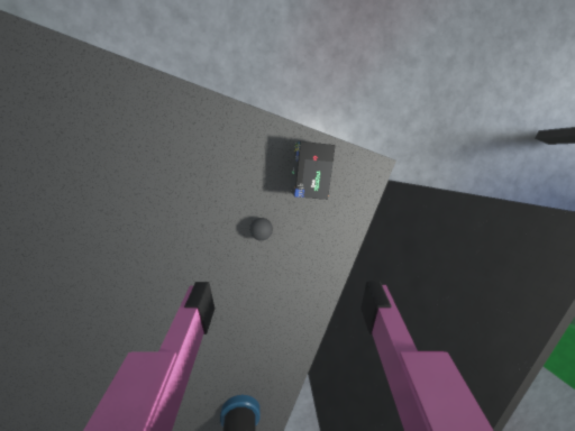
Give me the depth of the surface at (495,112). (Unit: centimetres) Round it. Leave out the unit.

121

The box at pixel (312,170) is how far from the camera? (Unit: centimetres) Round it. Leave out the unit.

39

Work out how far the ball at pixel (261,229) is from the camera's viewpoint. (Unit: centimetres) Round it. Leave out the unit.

43

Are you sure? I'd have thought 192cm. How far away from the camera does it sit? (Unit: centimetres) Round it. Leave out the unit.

43

